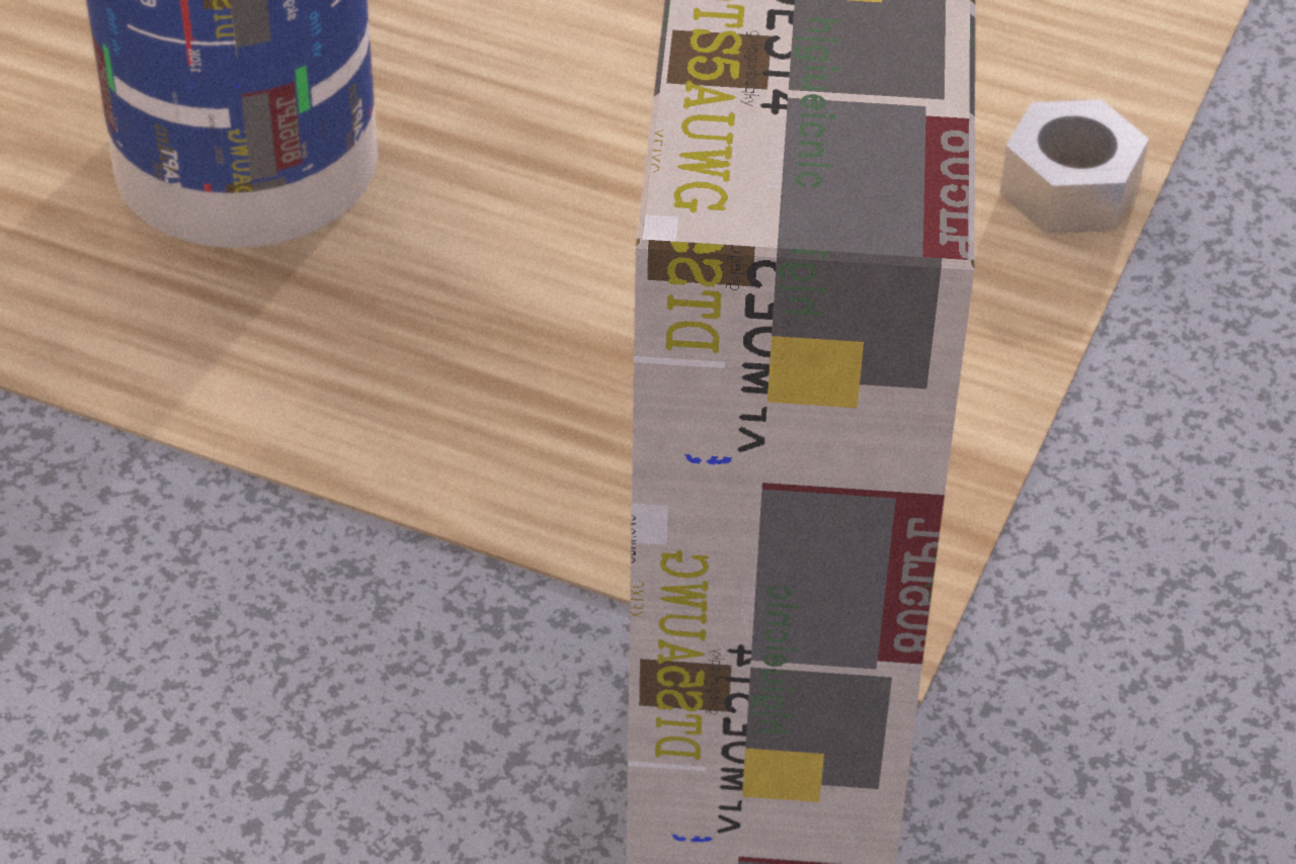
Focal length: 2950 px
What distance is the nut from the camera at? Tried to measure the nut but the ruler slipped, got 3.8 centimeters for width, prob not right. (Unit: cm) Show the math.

Real span ≈ 2.8 cm
Edge pixels: (1004, 157), (1141, 176)
Span in the image = √((1141 − 1004)² + (176 − 157)²) = 138 px
Distance = focal length × real span / span in the image = 2950 × 2.8 / 138 = 59.9 cm
